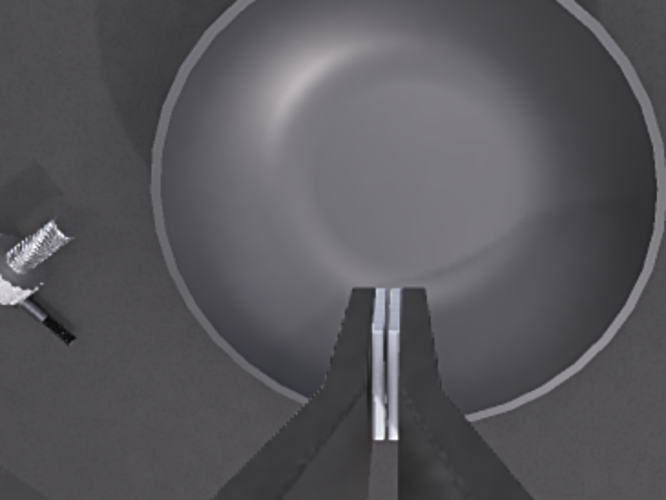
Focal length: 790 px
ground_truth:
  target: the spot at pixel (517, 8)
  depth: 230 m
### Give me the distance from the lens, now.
About 226 mm, going by the photo. Is 230 m a typo?

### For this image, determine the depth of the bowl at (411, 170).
approx. 270 mm

